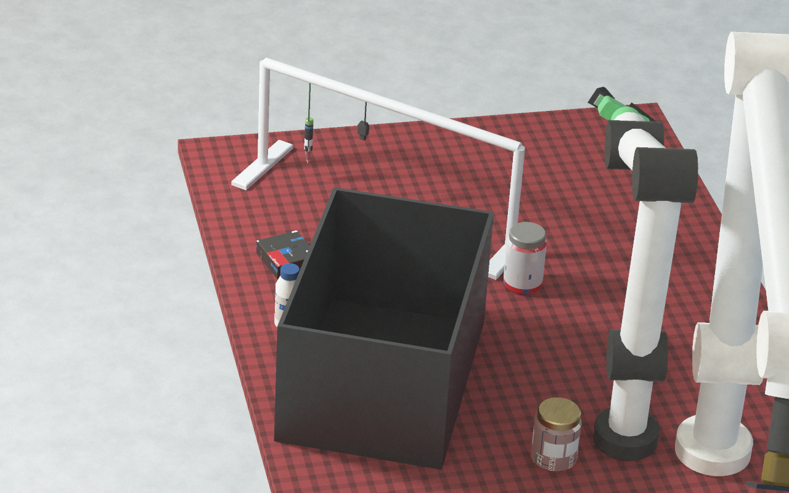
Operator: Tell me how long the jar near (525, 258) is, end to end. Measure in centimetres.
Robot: 12 centimeters
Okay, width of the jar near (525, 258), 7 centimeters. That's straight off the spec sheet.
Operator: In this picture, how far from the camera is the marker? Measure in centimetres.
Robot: 456 centimeters
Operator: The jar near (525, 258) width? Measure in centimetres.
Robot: 7 centimeters
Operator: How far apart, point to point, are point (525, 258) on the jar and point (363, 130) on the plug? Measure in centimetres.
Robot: 41 centimeters
